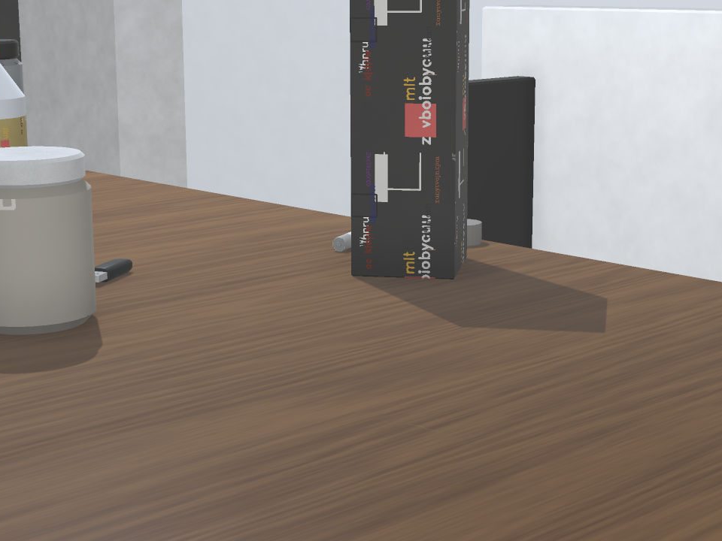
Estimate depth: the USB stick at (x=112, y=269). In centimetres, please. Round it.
92 cm

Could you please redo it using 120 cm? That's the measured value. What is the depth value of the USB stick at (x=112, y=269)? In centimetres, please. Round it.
120 cm

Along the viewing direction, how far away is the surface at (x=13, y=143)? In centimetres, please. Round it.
141 cm

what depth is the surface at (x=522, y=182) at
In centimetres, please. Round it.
330 cm

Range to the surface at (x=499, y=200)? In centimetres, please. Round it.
326 cm

